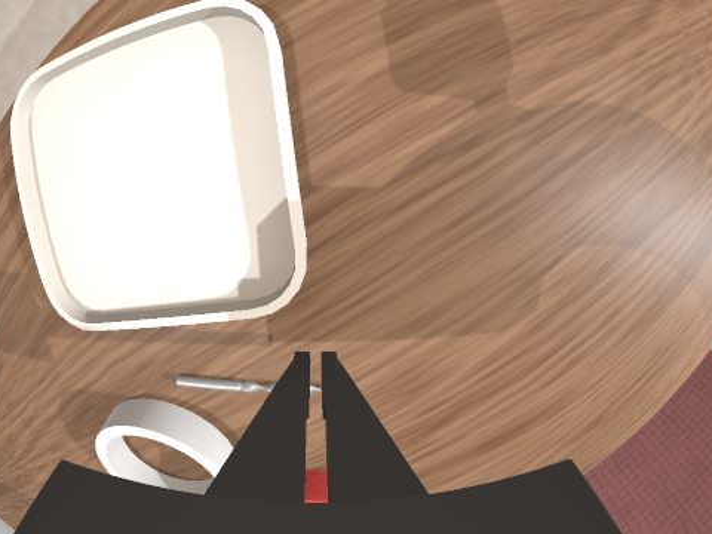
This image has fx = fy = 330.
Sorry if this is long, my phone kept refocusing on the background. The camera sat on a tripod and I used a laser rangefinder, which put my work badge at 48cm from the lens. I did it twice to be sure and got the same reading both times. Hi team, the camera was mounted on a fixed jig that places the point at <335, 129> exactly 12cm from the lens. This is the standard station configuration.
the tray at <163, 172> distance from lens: 11cm.
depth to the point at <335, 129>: 12cm.
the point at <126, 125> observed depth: 10cm.
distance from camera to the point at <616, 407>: 22cm.
